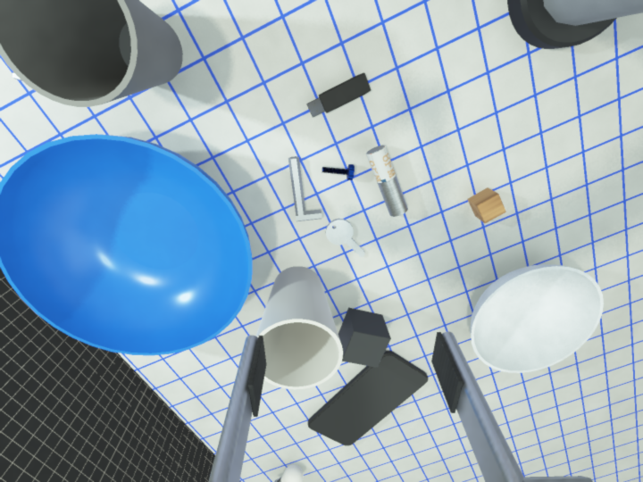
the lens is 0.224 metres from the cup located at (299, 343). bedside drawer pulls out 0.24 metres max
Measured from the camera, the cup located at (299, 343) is 0.224 metres away.
